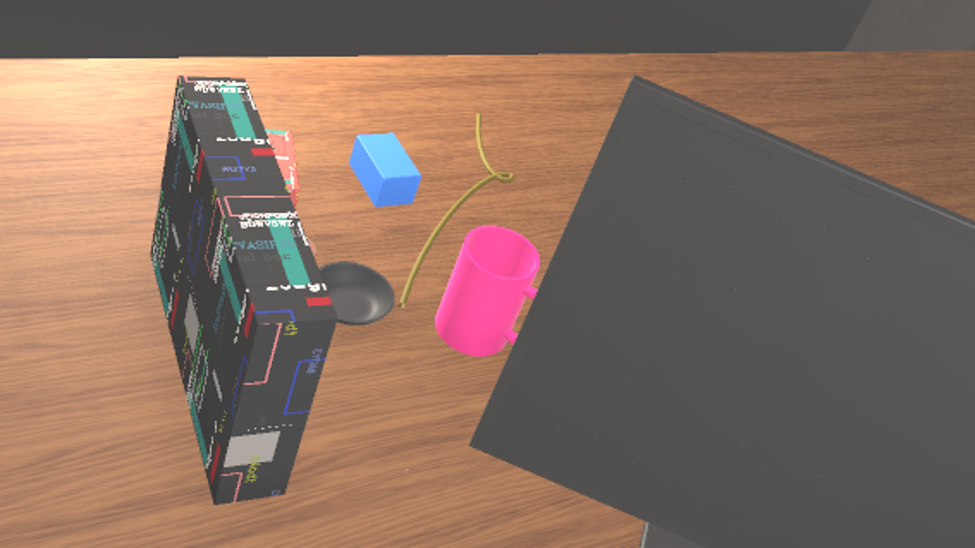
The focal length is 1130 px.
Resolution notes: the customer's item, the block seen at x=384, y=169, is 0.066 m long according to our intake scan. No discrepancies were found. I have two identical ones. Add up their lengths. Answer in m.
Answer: It works out to 0.132 m.
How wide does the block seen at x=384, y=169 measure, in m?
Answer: 0.044 m
